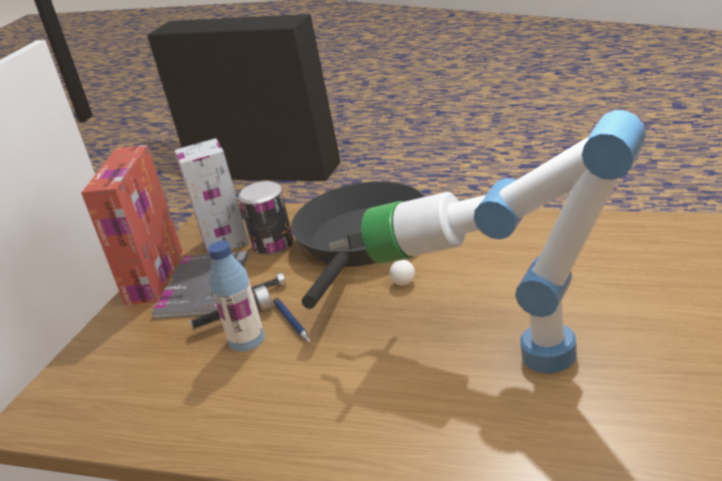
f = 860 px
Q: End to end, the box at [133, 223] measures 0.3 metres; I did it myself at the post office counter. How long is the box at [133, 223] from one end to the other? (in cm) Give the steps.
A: Actual span ~ 30.0 cm, as given
There's nothing to calculate: the length is 30.0 cm.
